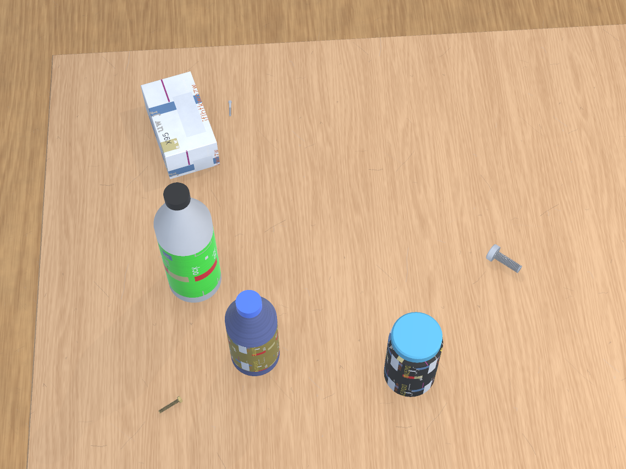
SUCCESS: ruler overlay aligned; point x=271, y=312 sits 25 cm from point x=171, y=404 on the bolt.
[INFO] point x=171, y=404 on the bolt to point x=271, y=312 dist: 25 cm
